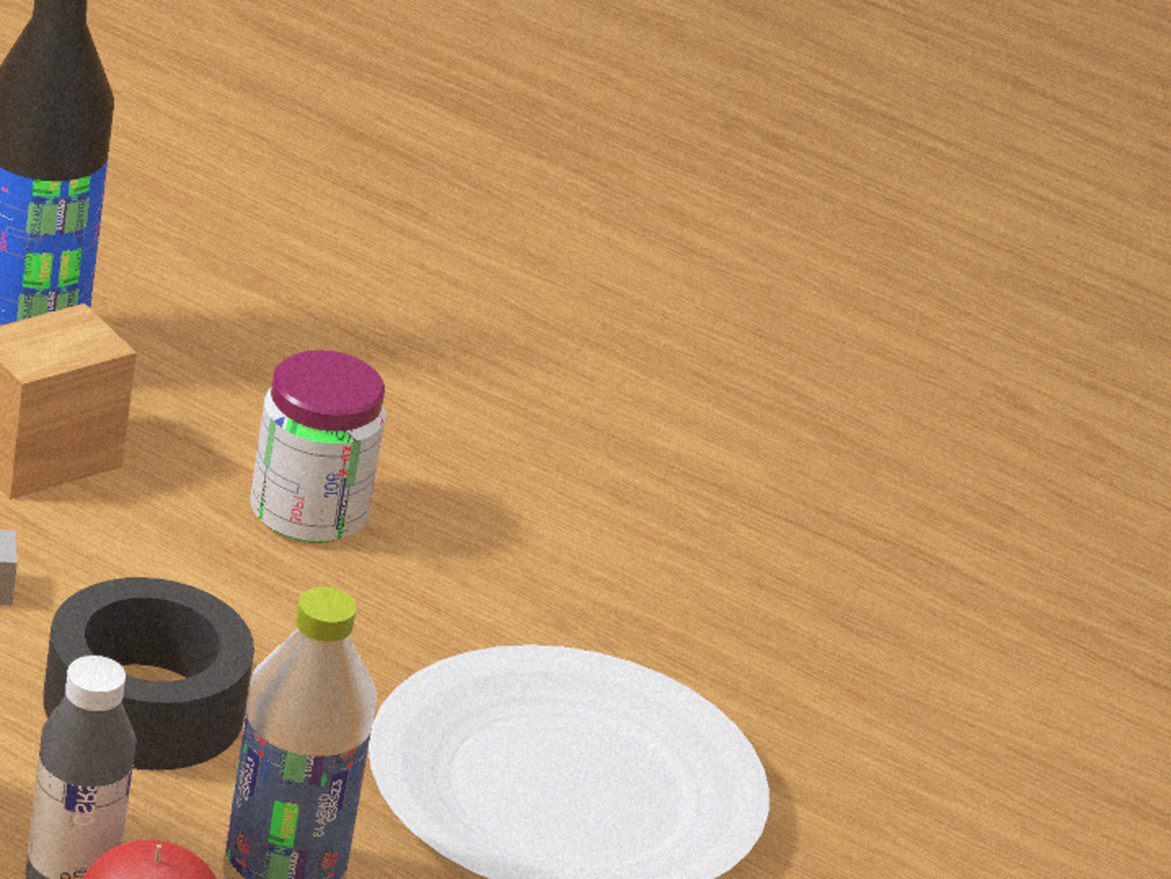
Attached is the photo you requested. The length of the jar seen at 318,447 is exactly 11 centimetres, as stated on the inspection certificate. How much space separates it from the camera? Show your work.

Actual size ≈ 11.0 cm, as given
Edges: (303, 540), (334, 351)
Apparent size = √((334 − 303)² + (540 − 351)²) = 192 px
Focal length ≈ 4650 px
Depth = focal length × actual size ÷ apparent size = 4650 × 11.0 ÷ 192 = 266.4 cm
